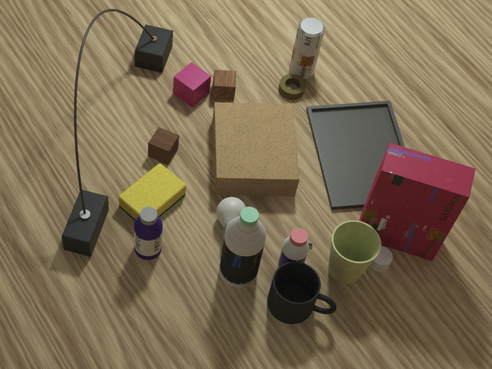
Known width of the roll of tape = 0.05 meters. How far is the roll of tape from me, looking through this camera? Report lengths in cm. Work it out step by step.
Real size = 5.0 cm (given)
Edge pixels: (279, 83), (304, 90)
Size in pixels = sqrt((304 - 279)^2 + (90 - 83)^2) = 26 px
Focal length: about 870 px
Depth = focal length * real size / size in pixels = 870 * 5.0 / 26 = 167.3 cm
